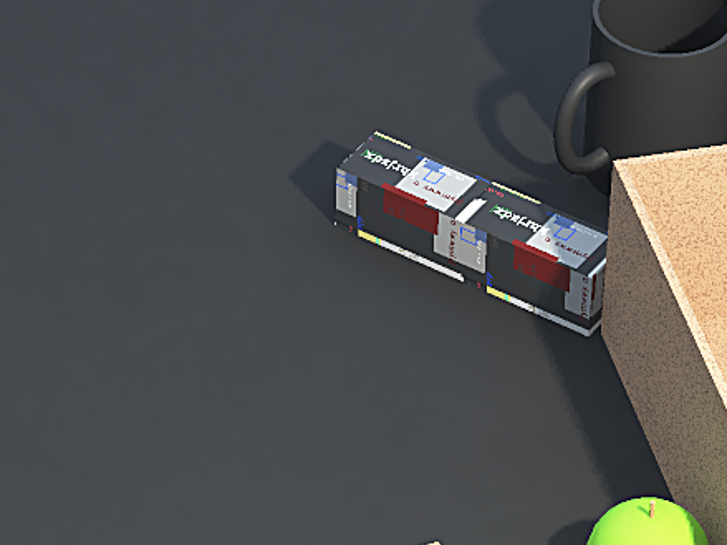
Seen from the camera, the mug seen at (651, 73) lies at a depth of 264 cm.
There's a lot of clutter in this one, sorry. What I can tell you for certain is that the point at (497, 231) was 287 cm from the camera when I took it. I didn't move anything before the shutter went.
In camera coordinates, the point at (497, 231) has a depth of 287 cm.
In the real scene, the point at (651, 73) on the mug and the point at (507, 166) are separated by 14 cm, point to point.
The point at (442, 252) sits 290 cm from the camera.
